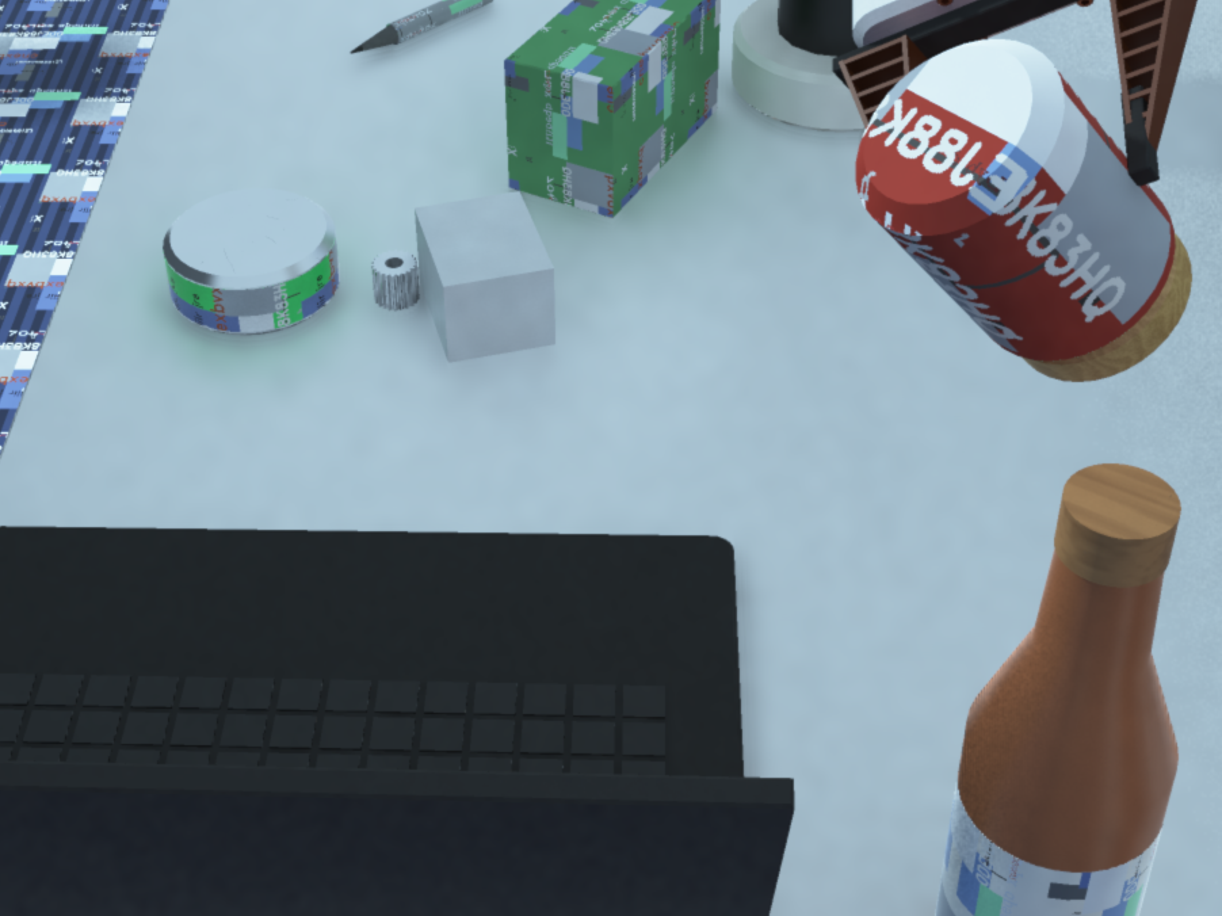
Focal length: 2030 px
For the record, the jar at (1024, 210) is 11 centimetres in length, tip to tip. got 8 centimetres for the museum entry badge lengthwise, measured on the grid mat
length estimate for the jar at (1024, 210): 11 centimetres
